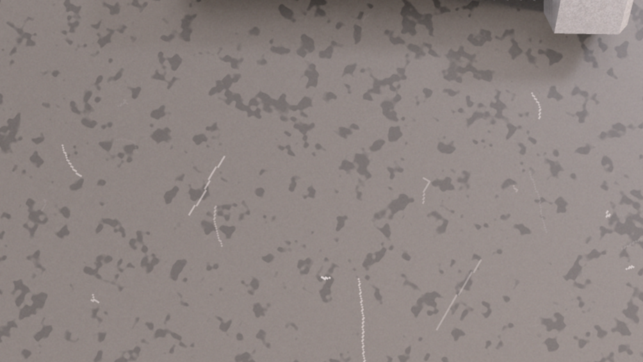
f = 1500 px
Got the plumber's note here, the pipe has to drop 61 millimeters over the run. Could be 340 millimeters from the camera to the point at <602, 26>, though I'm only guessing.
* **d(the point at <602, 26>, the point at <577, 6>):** 10 millimeters
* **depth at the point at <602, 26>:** 352 millimeters
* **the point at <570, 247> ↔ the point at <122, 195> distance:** 109 millimeters
